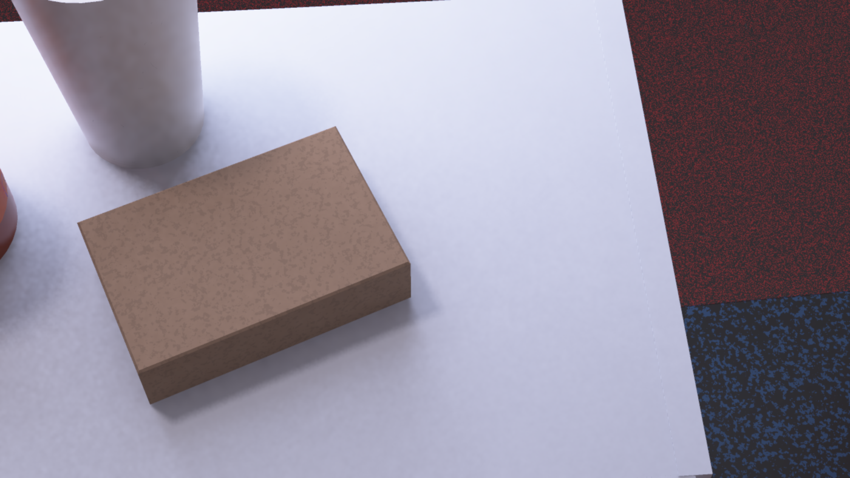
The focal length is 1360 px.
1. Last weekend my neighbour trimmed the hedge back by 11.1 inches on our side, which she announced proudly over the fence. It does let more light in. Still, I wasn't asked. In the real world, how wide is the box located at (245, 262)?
roughly 2.8 inches
